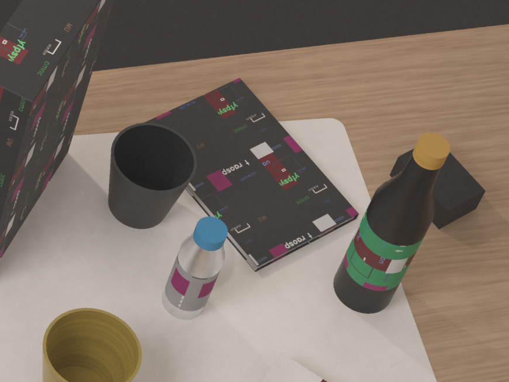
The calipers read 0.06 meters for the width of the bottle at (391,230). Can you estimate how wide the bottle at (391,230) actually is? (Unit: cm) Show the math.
True span ≈ 6.0 cm (given)
Answer: 6.0 cm
